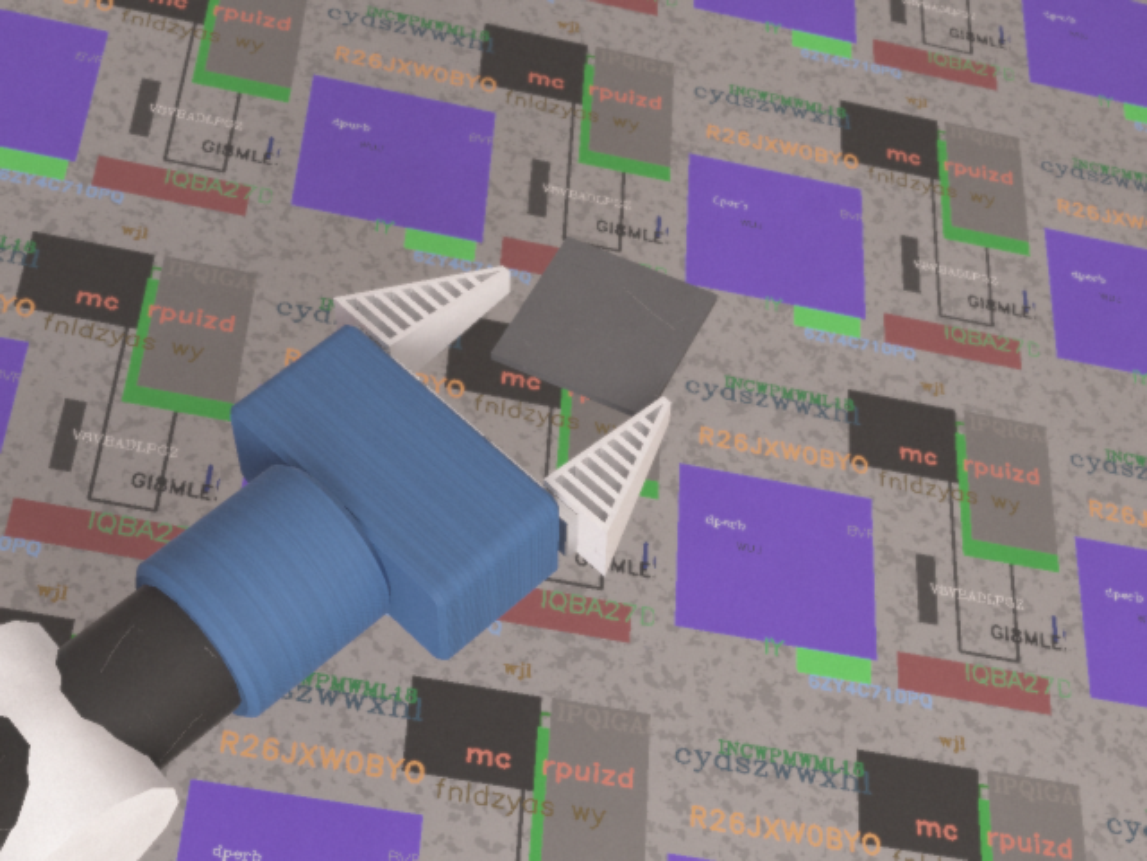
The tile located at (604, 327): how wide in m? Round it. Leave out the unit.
0.06
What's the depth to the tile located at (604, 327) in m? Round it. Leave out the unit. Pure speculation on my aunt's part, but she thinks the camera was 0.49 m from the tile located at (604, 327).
0.82
